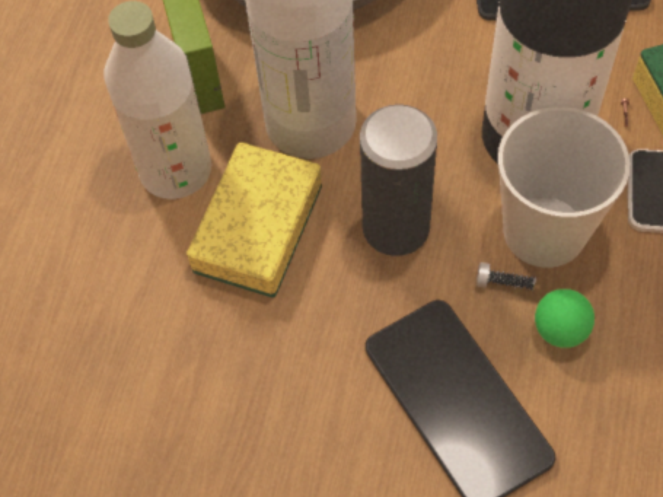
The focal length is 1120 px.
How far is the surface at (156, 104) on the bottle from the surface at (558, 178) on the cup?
31.2 centimeters.
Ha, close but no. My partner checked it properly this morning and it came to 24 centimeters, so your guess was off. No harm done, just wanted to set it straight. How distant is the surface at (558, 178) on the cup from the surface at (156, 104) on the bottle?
24 centimeters.
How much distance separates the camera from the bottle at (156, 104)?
61 centimeters.
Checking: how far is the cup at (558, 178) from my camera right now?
66.7 centimeters.
